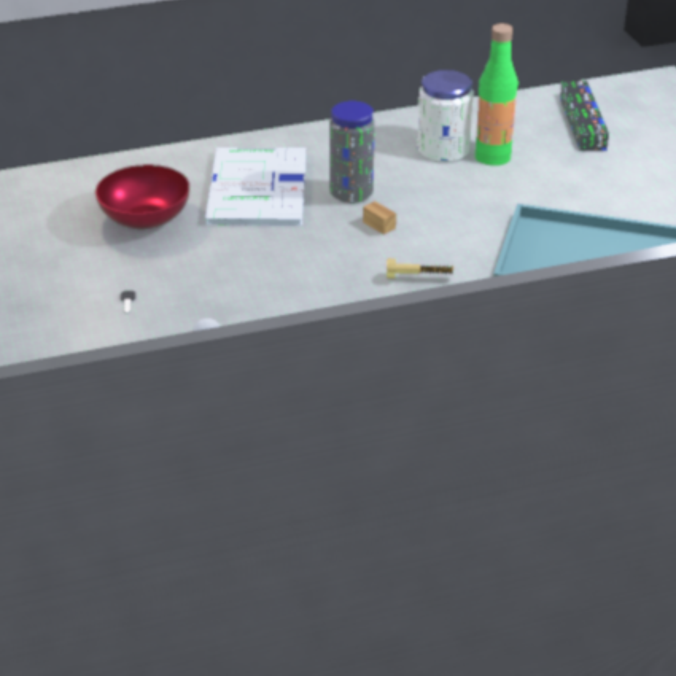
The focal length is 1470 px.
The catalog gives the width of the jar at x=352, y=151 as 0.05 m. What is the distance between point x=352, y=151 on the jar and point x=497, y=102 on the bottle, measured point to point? 0.2 m
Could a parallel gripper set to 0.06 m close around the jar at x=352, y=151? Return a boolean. True
